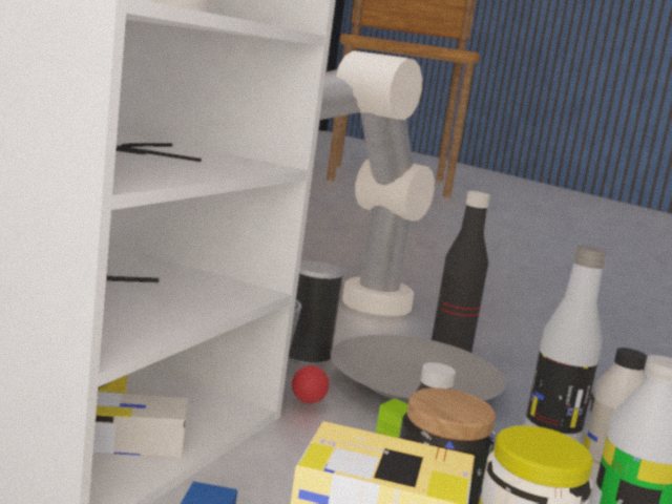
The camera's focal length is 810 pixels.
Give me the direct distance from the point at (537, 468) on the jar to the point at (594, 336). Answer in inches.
11.7 in or so.

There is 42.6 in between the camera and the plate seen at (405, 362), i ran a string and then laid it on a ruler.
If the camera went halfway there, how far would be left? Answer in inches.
That would be 21.3 in.

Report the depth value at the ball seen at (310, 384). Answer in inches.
35.4 in from the camera.

